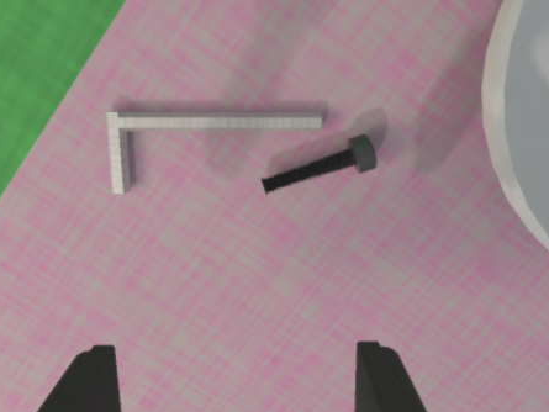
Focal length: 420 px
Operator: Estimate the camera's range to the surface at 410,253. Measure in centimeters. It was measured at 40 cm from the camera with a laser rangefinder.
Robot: 40 cm.
